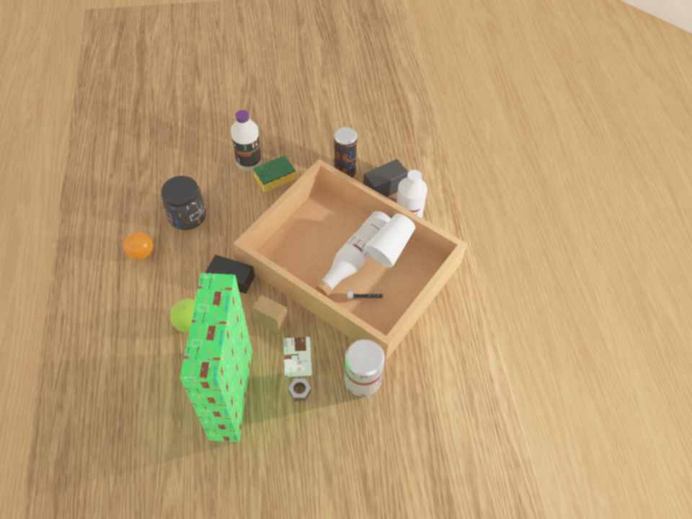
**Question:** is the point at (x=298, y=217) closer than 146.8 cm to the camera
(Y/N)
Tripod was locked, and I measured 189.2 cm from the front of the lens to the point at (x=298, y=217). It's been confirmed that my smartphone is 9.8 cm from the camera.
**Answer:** N

